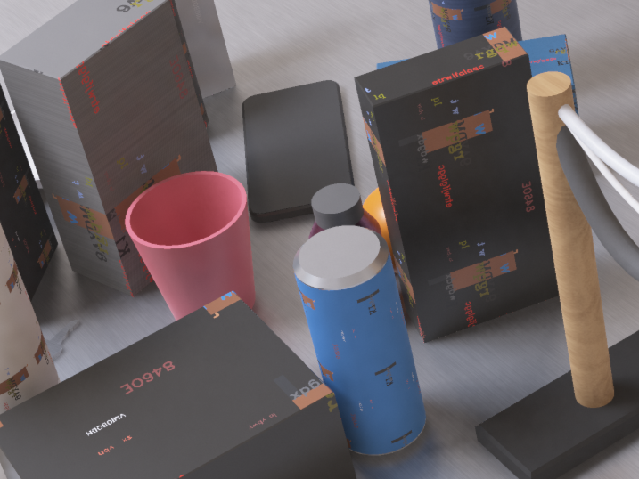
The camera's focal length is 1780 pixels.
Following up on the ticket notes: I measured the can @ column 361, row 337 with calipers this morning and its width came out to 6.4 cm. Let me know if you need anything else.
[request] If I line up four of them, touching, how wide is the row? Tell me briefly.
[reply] That comes to 25.6 cm.
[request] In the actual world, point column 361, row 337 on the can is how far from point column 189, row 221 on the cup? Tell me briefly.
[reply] I get 29 cm.
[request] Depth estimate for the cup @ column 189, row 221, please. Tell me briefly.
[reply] It's 146.1 cm away.
